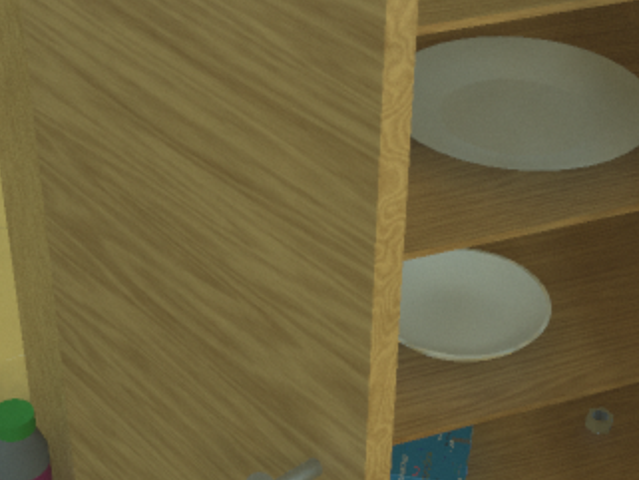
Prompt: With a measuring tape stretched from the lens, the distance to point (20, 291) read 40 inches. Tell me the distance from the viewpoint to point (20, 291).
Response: 40 inches

